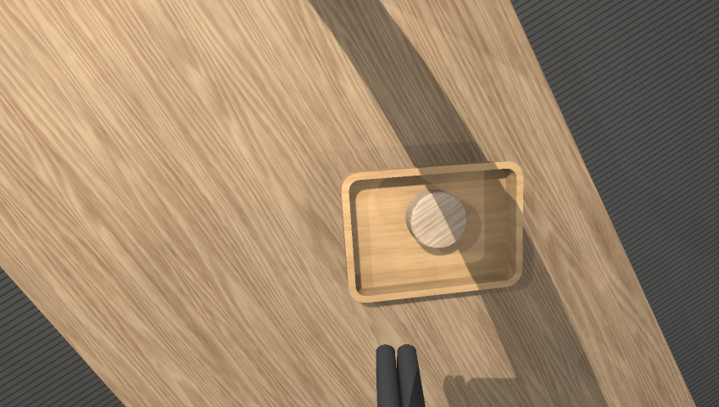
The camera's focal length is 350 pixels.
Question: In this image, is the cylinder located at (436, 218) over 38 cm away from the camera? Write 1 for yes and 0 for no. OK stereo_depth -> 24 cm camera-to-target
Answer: 0

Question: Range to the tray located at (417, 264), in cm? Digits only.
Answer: 26

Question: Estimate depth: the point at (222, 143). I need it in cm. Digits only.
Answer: 23

